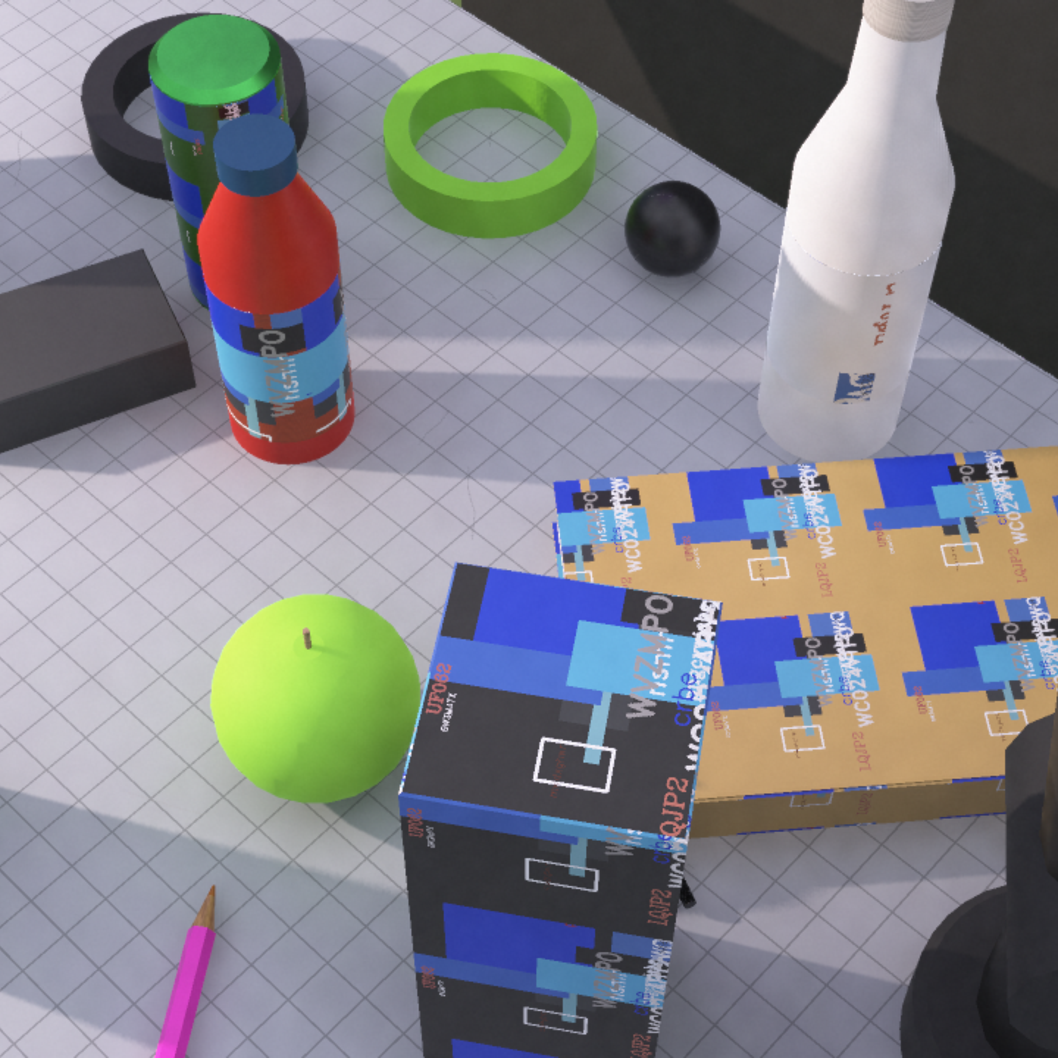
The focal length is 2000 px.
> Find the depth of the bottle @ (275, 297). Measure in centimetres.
Somewhere near 76cm.
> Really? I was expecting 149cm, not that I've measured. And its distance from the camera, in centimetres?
76cm, roughly.
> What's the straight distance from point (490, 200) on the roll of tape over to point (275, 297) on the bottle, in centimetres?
Roughly 17cm.
